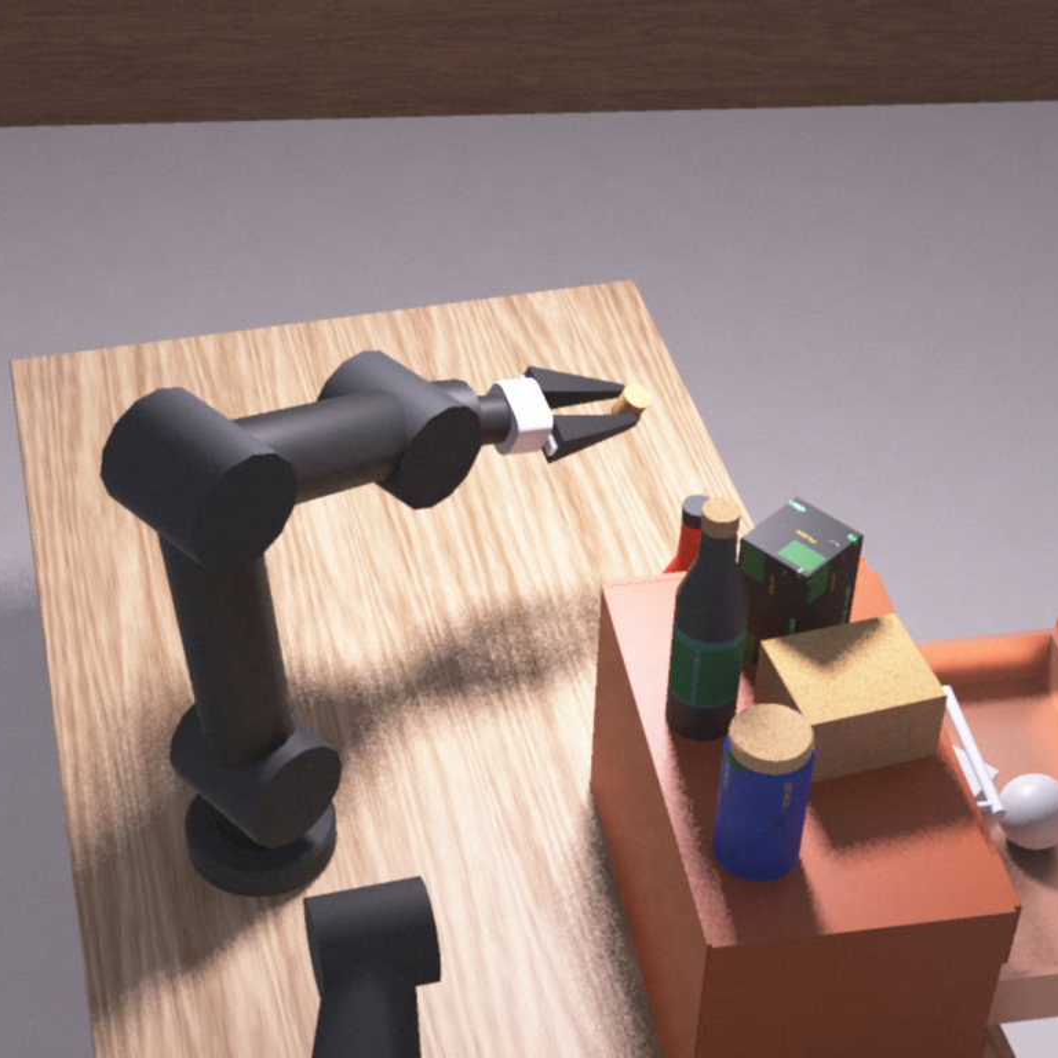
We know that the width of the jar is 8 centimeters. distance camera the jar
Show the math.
Physical size = 8.0 cm (your figure)
Edges: (719, 786), (808, 799)
Apparent size = sqrt((808 - 719)^2 + (799 - 786)^2) = 90 px
Focal length ≈ 2230 px
Distance from the camera = focal length * physical size / apparent size = 2230 * 8.0 / 90 = 198.2 cm
